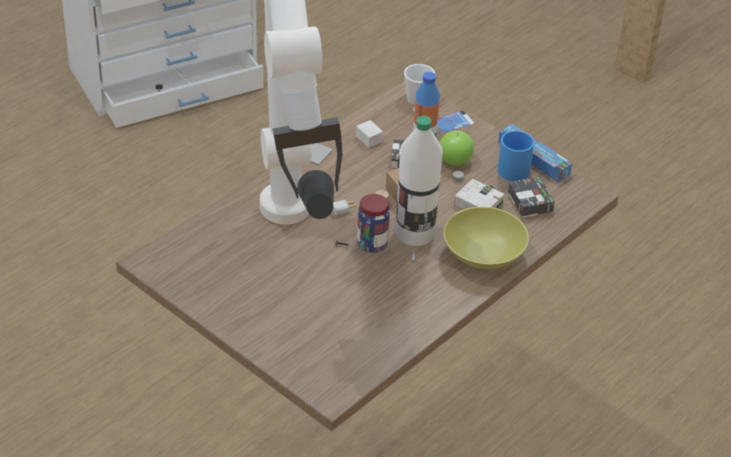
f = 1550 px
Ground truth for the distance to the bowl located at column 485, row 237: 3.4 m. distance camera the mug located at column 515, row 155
3.5 m.
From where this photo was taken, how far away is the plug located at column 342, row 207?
3.43 m.
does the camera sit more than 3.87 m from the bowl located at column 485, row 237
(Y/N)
N
